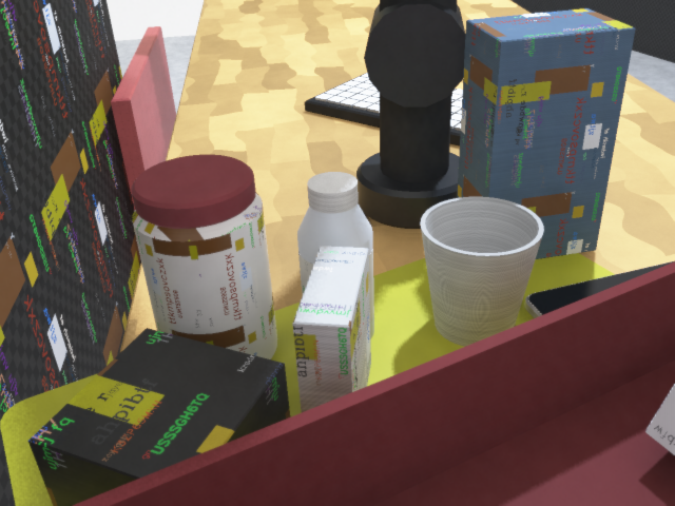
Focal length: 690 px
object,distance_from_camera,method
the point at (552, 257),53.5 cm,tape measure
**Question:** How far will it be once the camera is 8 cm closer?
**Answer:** That comes to 45.5 cm.

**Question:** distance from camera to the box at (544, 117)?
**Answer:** 47.2 cm.

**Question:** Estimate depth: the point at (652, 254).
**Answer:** Depth: 53.5 cm.

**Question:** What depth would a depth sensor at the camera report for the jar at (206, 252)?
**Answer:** 37.1 cm from the camera.

